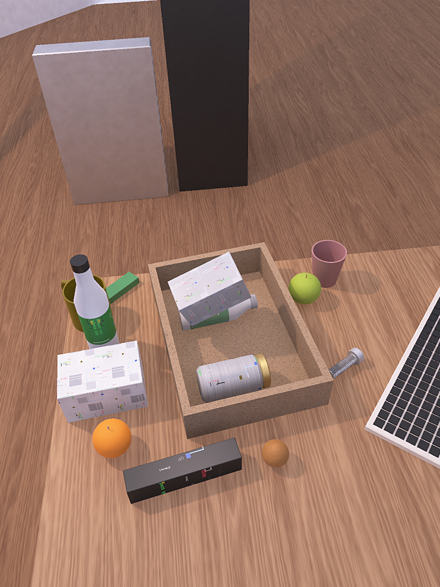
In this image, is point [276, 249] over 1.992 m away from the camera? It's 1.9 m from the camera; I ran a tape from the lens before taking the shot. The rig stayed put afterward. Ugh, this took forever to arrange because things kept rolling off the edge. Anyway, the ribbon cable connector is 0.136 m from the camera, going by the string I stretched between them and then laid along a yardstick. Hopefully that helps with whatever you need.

No

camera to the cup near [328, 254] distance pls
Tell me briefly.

The camera sees the cup near [328, 254] at a depth of 0.987 m.

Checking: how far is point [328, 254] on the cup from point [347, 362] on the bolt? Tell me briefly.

Point [328, 254] on the cup and point [347, 362] on the bolt are 0.241 m apart.

